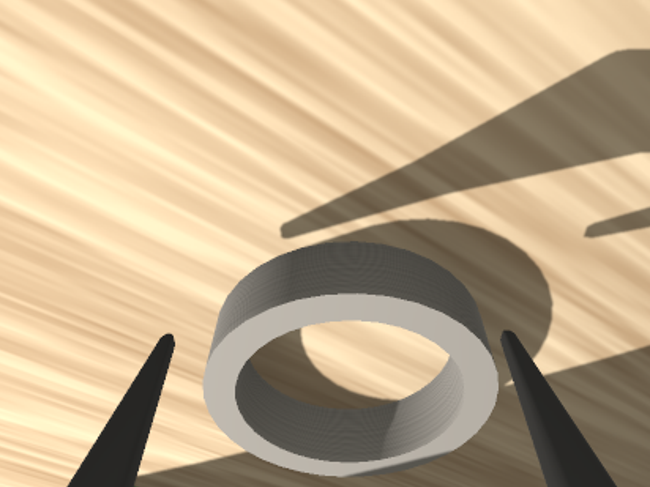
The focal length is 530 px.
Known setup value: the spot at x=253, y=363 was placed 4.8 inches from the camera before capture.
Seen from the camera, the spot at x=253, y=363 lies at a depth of 4.8 inches.
